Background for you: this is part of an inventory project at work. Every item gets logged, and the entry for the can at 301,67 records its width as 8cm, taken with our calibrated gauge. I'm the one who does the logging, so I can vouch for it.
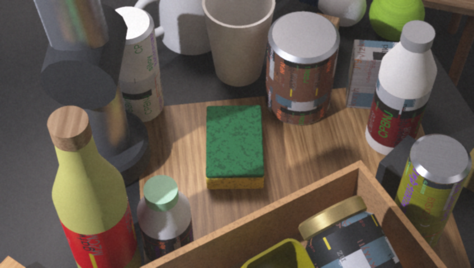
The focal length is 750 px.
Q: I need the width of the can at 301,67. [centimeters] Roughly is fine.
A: 8cm
